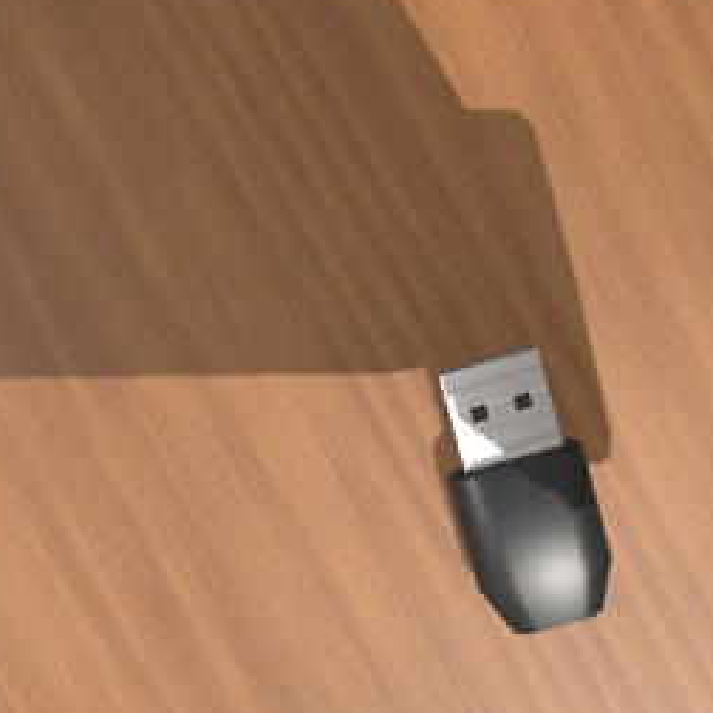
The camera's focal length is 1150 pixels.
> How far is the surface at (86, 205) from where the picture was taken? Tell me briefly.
Estimated at 14.1 cm.
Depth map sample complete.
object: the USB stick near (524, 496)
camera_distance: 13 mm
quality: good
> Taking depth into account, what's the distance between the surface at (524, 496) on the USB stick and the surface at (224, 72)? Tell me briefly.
About 6.2 cm.
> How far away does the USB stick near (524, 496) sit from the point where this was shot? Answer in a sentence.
Roughly 13.3 cm. The 13 mm figure must have the wrong number or unit.
